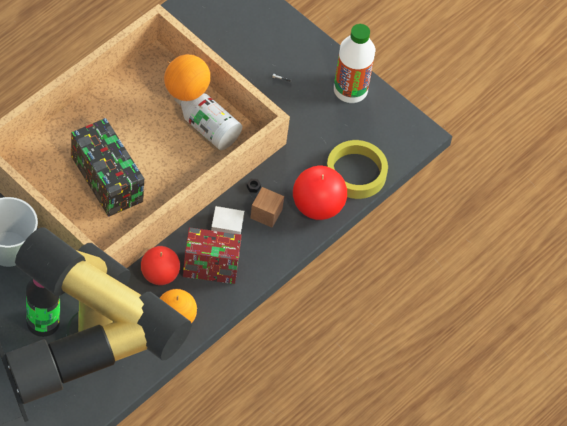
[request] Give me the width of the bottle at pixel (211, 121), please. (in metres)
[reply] 0.05 metres
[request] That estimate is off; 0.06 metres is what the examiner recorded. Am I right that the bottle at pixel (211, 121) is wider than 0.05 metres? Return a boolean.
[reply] true
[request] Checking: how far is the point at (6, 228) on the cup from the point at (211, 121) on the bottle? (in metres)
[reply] 0.41 metres
